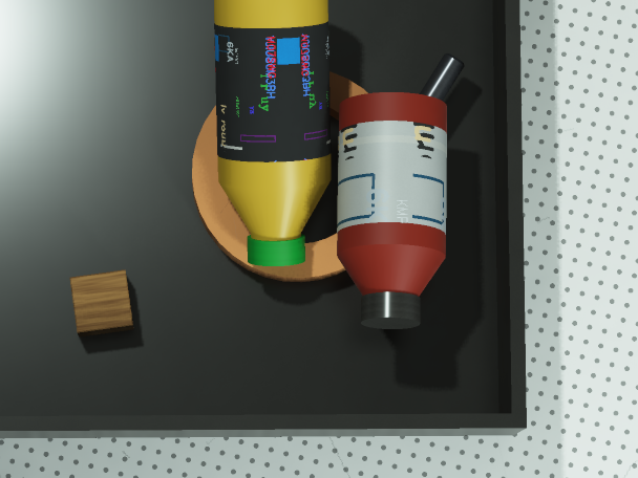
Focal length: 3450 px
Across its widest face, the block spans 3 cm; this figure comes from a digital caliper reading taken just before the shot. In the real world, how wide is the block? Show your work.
True span ≈ 3.0 cm (your figure)
Answer: 3.0 cm
